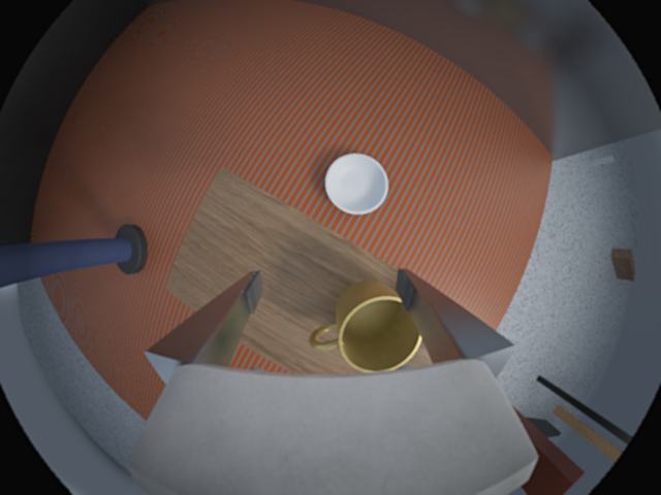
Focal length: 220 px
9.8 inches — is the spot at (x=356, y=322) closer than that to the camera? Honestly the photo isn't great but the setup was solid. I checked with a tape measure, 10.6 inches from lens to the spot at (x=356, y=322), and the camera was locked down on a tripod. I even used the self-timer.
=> nope
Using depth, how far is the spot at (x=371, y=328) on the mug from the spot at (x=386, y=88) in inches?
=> 13.4
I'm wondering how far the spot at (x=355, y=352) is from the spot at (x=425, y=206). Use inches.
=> 7.8
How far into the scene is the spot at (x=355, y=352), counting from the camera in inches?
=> 8.9
